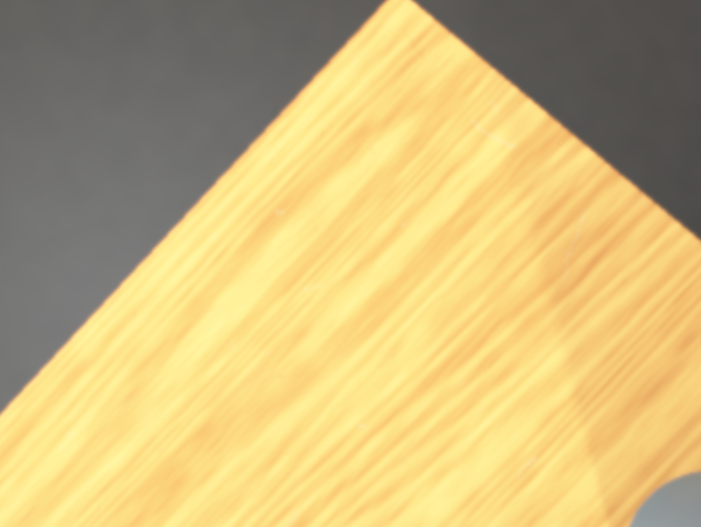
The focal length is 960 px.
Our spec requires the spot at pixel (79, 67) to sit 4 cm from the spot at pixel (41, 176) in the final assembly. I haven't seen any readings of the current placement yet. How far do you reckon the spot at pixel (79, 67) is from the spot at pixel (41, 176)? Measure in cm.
4.4 cm
